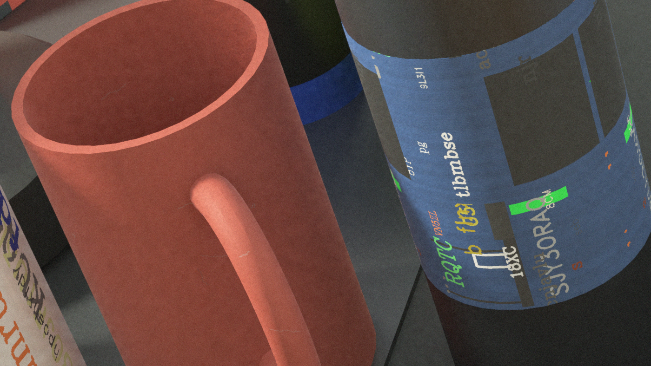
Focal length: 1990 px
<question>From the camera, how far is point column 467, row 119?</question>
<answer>44.6 centimetres</answer>
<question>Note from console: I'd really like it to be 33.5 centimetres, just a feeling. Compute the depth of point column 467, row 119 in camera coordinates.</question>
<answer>44.6 centimetres</answer>
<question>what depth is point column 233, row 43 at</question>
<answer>51.6 centimetres</answer>
